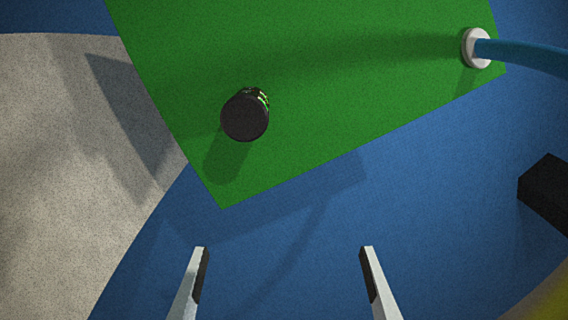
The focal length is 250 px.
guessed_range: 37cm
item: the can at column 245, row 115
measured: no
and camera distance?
32.5cm
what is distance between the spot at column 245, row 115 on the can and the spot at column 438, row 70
39.5cm
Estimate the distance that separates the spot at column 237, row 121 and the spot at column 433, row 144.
135.1cm
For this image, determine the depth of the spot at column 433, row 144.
130.3cm
